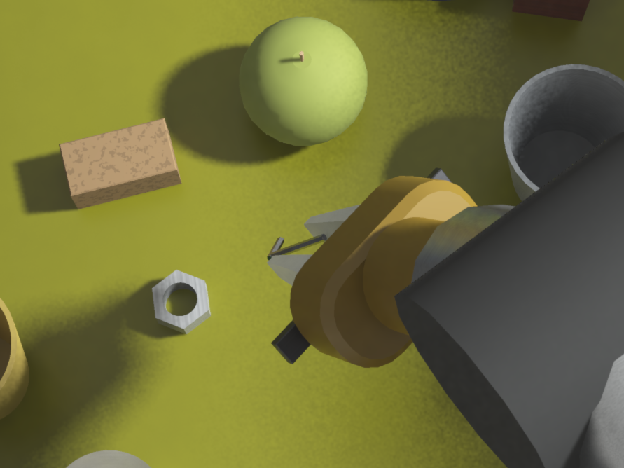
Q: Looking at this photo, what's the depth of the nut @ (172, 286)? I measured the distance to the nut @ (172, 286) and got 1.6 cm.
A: I think there's been a mix-up: it looks like 94 cm, not 1.6 cm.
